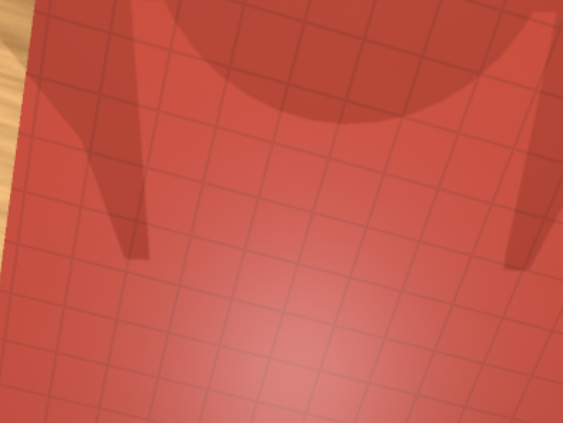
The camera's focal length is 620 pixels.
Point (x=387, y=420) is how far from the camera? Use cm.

16.2

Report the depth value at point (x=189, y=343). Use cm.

15.8

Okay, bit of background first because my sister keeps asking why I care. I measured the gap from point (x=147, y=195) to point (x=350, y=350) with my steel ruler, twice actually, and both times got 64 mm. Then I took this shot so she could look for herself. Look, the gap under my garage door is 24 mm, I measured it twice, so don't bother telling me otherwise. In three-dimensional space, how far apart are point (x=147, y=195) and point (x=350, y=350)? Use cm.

6.4

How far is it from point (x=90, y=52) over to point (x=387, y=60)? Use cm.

6.5

